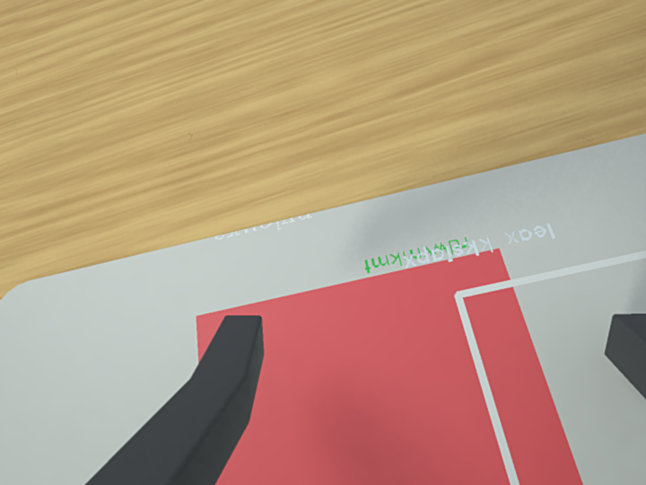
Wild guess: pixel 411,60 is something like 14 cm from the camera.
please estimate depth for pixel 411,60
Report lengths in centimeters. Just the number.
19
